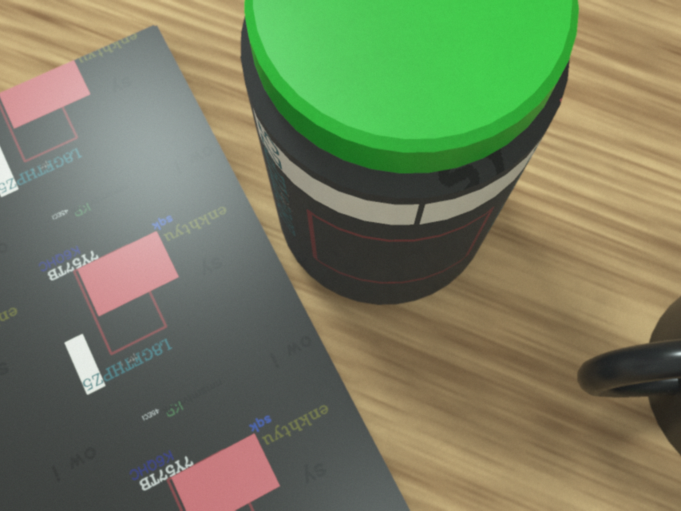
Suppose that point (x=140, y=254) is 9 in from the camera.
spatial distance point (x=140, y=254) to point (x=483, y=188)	5 in
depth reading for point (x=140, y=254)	9 in
